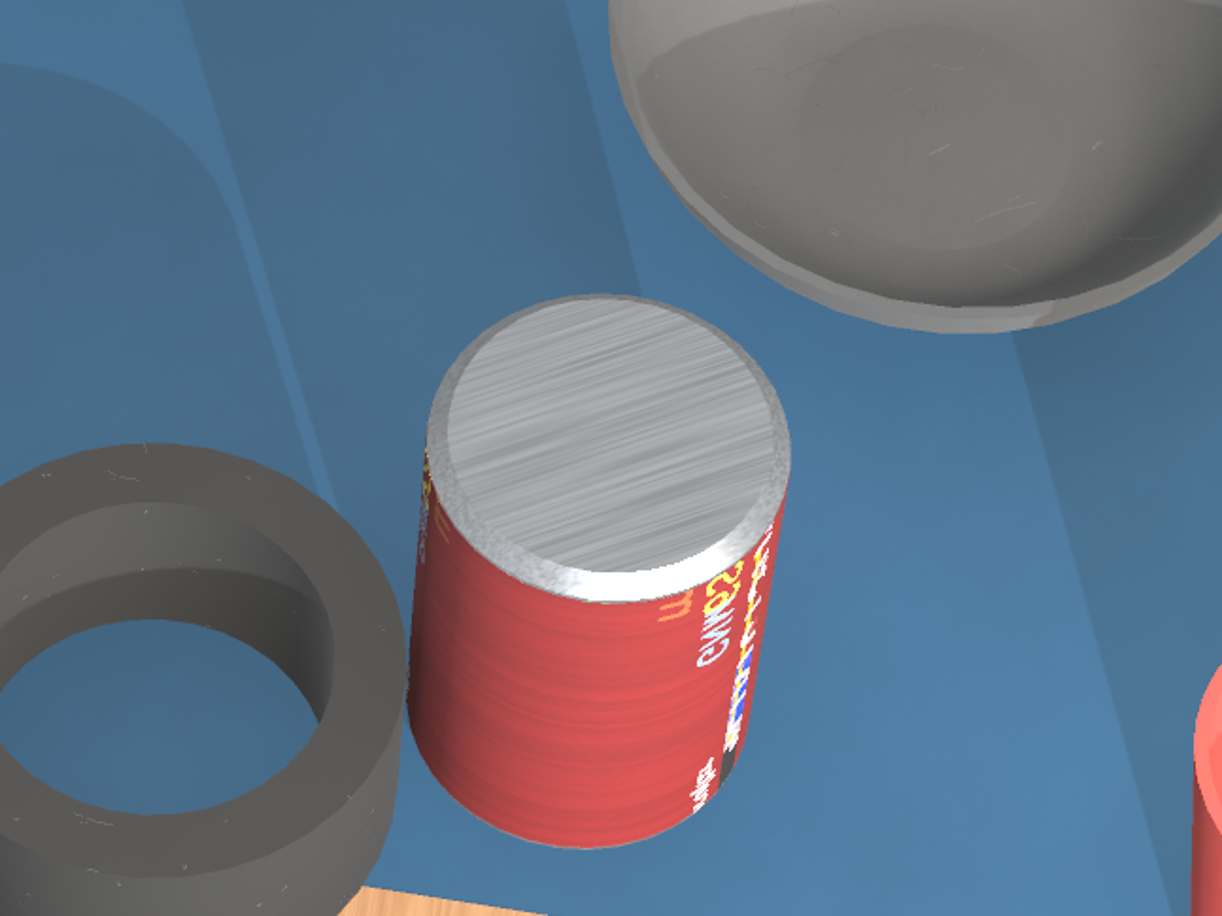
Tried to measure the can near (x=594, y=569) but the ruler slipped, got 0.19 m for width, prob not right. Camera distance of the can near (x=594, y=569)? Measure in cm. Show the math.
Actual size ≈ 7.2 cm
Opposite edges: (417, 555), (769, 587)
Size in the image = √((769 − 417)² + (587 − 555)²) = 353 px
Focal length ≈ 6940 px
Depth = focal length × actual size ÷ size in the image = 6940 × 7.2 ÷ 353 = 141.6 cm
